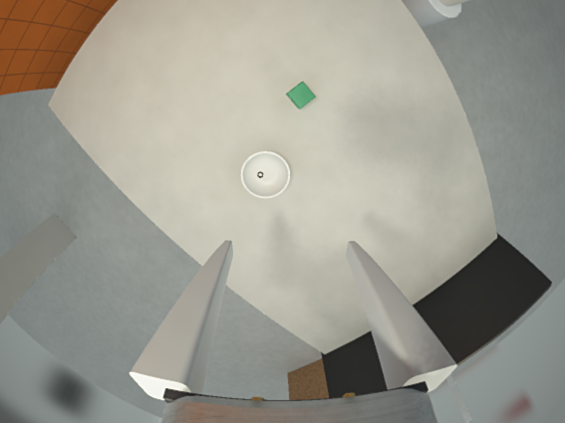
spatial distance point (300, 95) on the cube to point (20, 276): 162.7 cm
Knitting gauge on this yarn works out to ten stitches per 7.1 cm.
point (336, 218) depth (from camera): 45.9 cm
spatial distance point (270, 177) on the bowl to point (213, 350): 197.6 cm
